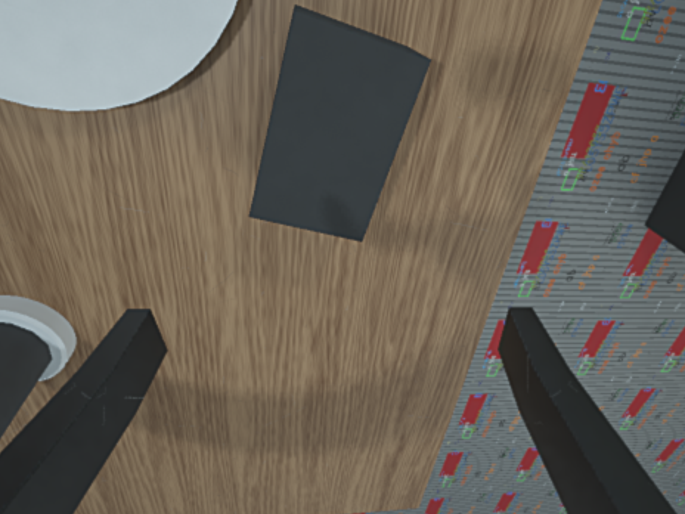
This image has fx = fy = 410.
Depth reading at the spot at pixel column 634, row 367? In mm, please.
1635 millimeters
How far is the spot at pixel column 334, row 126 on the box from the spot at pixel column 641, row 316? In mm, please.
1687 millimeters
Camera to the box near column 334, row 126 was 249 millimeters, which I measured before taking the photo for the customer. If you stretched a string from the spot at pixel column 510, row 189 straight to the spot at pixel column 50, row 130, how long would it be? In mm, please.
361 millimeters
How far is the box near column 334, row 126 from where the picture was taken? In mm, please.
249 millimeters
